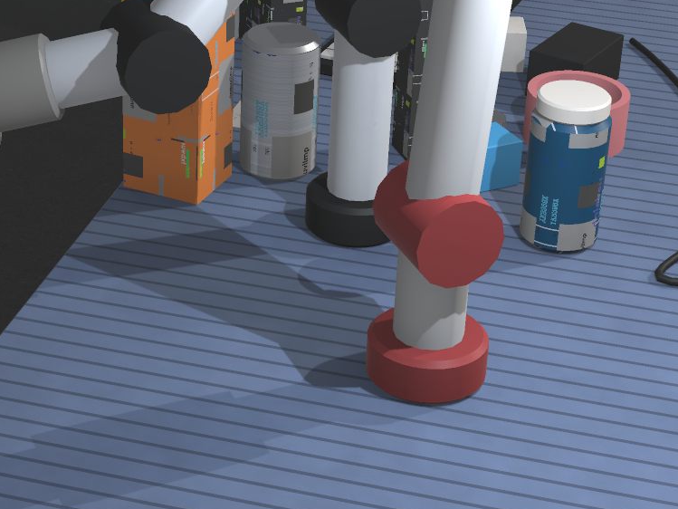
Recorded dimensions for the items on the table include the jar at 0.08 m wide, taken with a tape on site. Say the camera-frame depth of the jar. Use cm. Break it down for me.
Actual size = 8.0 cm (as stated)
Opposite edges: (527, 162), (605, 171)
Size in pixels = √((605 - 527)² + (171 - 162)²) = 79 px
Focal length ≈ 1770 px
Distance = focal length × actual size / size in pixels = 1770 × 8.0 / 79 = 179.2 cm
